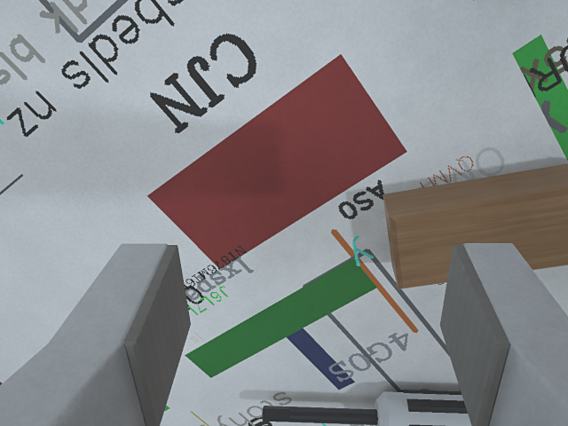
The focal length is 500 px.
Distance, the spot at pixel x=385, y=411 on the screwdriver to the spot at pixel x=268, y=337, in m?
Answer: 0.049m
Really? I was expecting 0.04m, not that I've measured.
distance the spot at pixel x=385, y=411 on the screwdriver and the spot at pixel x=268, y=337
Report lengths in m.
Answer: 0.049m
